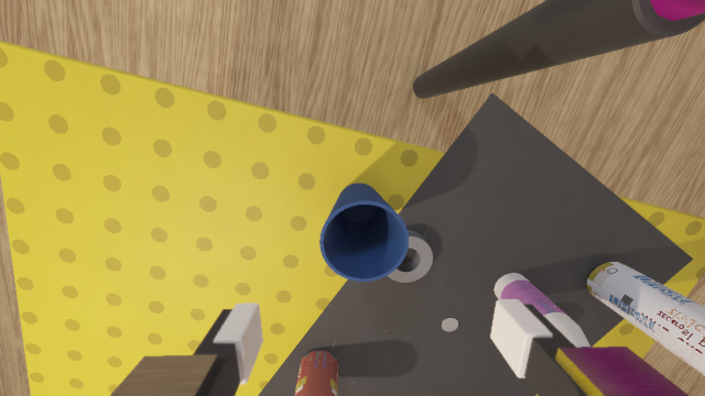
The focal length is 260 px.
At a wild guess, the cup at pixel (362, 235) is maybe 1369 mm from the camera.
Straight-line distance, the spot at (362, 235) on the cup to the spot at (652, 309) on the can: 303 mm.
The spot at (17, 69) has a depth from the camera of 261 mm.
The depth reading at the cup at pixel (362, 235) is 283 mm.
